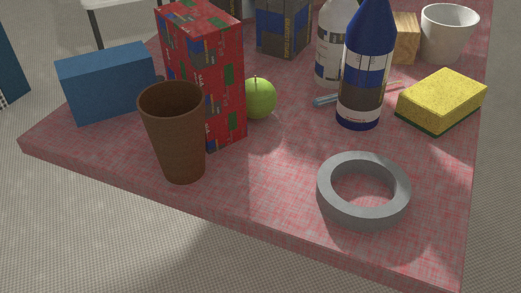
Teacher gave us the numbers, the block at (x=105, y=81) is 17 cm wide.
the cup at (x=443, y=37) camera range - 92.5 cm
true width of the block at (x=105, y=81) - 17 cm
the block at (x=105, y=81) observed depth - 80.1 cm
